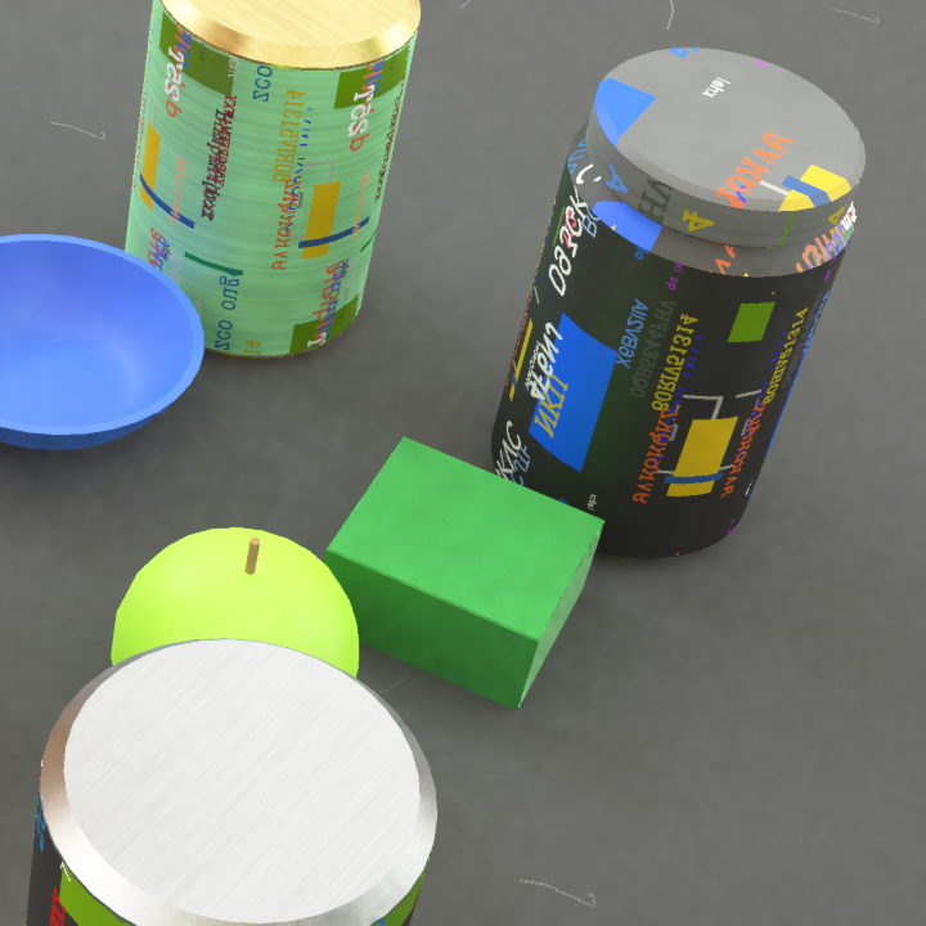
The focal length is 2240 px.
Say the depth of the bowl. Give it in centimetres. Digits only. 65.5
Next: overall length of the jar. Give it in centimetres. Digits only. 12.9
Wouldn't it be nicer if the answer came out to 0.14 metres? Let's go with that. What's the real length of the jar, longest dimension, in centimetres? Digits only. 12.9
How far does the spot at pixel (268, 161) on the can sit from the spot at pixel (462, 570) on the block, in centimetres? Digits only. 12.7
